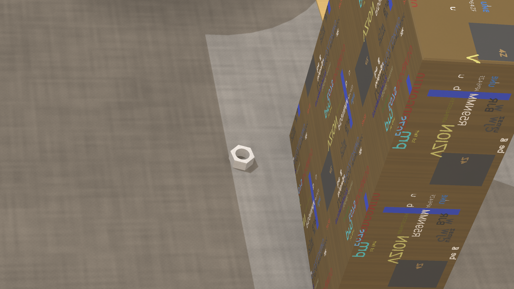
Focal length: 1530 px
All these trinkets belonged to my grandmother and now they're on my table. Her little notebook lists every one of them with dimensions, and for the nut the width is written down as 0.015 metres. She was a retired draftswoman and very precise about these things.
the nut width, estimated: 0.015 metres
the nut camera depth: 0.939 metres
